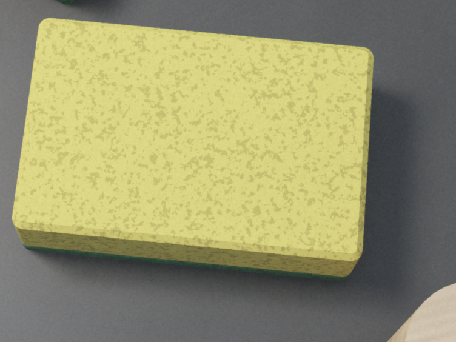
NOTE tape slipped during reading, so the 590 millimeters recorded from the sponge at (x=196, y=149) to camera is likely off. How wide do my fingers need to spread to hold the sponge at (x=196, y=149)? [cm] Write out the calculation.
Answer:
Depth ~ 45.8 cm
Opposite edges: (184, 265), (206, 33)
Apparent size = sqrt((206 - 184)**2 + (265 - 33)**2) = 233 px
Focal length ~ 1390 px
Physical size = depth * apparent size / focal length = 45.8 * 233 / 1390 = 7.7 cm
